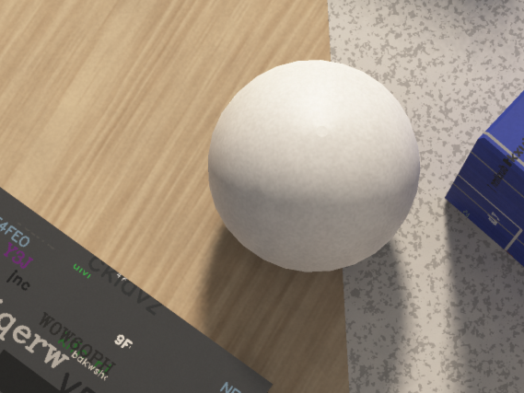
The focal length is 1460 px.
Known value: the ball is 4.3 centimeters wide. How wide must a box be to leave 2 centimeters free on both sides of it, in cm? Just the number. 8.3
